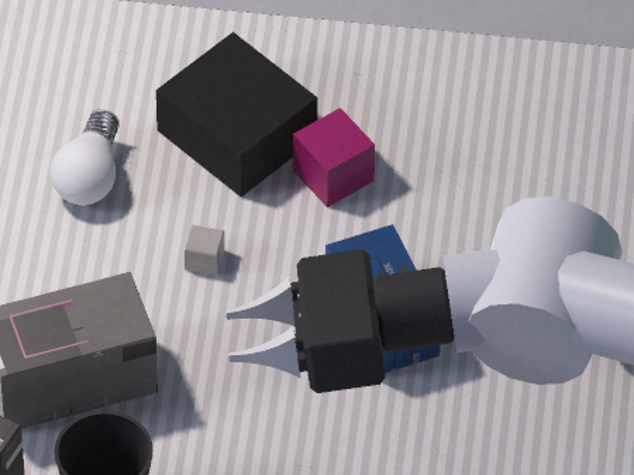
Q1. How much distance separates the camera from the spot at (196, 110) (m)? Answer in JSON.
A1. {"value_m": 3.92}

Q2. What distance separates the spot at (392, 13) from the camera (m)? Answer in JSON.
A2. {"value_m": 4.92}

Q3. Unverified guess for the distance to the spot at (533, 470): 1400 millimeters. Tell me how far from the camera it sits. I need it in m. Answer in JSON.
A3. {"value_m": 3.78}

